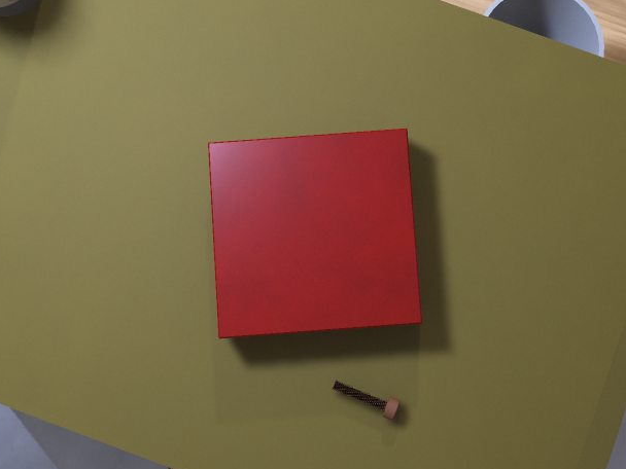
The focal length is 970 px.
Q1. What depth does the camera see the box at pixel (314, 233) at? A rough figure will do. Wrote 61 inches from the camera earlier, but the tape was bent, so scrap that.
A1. 20 inches

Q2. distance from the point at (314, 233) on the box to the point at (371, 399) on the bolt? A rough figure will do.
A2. 4 inches

